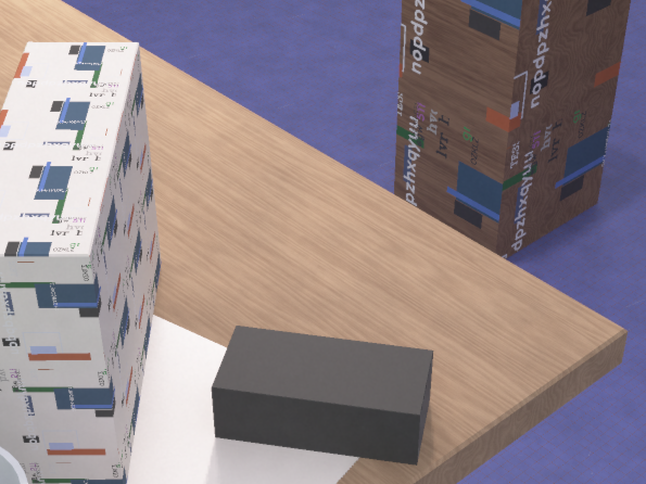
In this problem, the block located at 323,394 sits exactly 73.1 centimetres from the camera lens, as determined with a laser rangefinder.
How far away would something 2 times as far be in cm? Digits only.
146.2
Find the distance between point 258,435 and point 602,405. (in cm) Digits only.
161.1
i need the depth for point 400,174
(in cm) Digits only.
271
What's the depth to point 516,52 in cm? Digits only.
231.3
